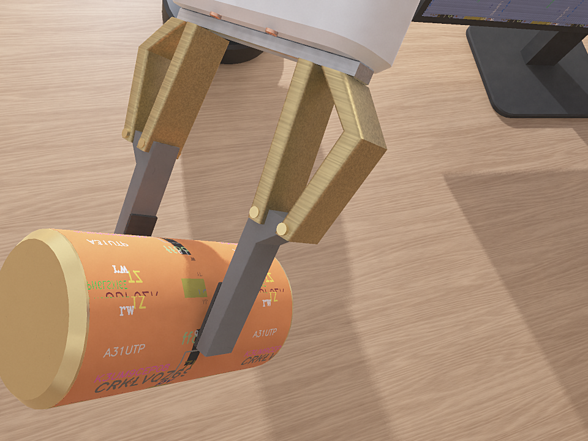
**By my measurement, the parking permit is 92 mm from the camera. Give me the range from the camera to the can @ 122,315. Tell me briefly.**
184 mm, roughly.

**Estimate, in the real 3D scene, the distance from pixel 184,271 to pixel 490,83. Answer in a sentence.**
They're about 671 mm apart.

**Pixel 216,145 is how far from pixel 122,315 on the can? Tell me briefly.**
Estimated: 439 mm.

